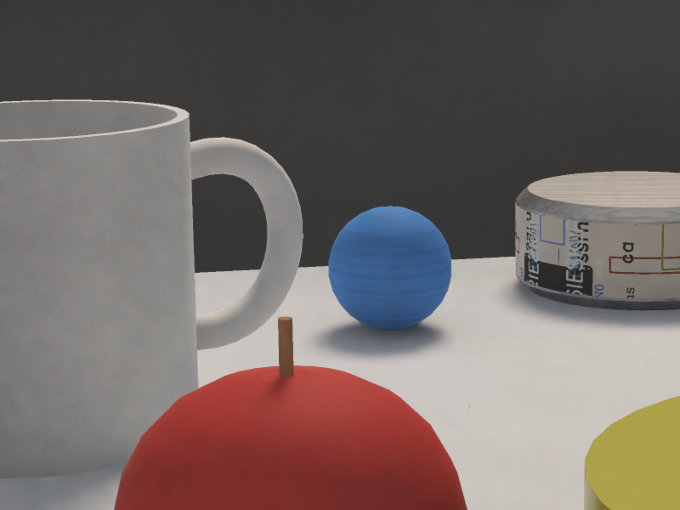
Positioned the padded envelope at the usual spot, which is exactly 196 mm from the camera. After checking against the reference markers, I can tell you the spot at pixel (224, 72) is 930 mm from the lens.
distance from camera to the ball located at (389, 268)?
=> 542 mm
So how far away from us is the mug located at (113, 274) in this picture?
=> 424 mm
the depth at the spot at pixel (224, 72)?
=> 930 mm
